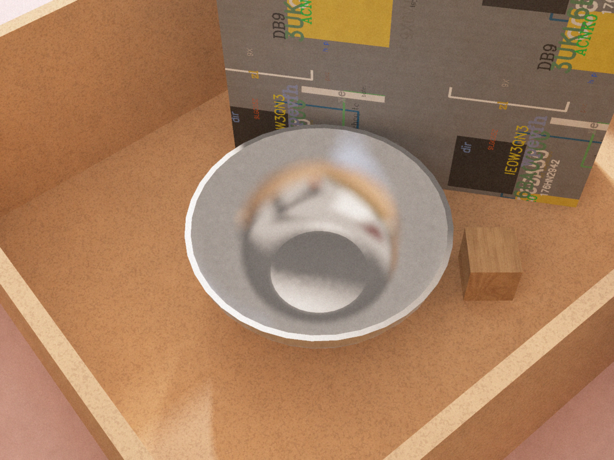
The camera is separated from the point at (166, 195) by 0.508 metres.
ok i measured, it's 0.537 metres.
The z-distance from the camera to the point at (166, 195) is 0.537 metres.
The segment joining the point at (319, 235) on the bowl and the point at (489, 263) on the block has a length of 0.106 metres.
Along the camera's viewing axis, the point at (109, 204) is 0.534 metres out.
